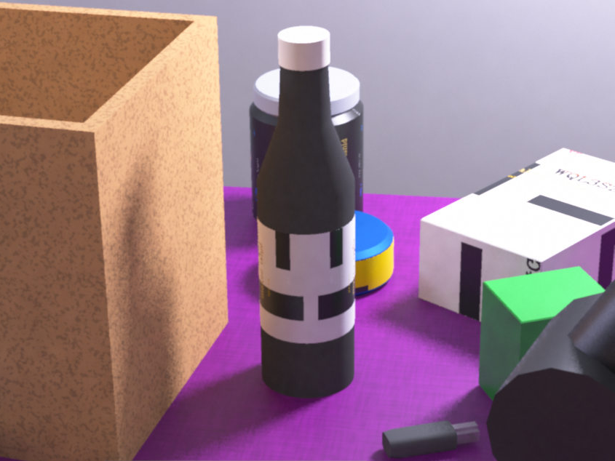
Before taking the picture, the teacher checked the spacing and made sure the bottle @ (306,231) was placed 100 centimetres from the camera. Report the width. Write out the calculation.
Distance = 100.0 cm (as stated)
Endpoints: (258, 212), (354, 212)
Apparent size = 354 - 258 = 96 px
Focal length ~ 1650 px
Real size = distance * apparent size / focal length = 100.0 * 96 / 1650 = 5.8 cm
